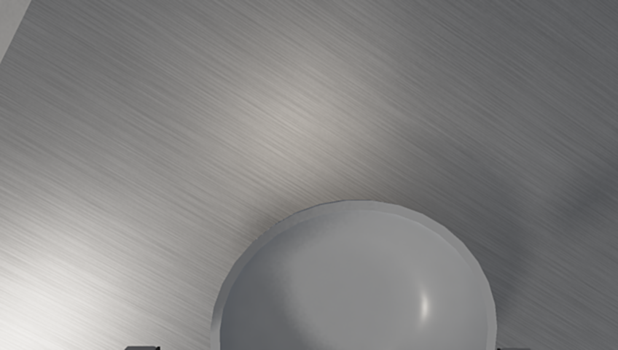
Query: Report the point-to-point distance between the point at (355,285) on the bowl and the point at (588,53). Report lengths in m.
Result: Roughly 0.118 m.
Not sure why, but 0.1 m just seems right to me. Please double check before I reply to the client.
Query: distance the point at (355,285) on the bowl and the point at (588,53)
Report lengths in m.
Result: roughly 0.118 m
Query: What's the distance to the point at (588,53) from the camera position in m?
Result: 0.15 m, roughly.
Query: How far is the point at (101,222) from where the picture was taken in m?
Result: Estimated at 0.154 m.
